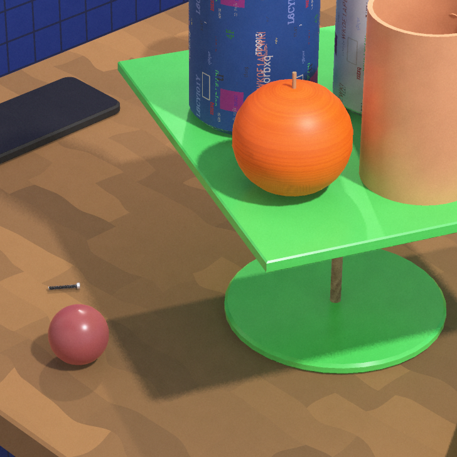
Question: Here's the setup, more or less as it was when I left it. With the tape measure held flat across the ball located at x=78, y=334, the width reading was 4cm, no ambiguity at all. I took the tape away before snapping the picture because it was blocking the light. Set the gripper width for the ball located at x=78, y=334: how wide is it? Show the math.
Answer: True size ≈ 4.0 cm, as given
So the width is 4.0 cm.
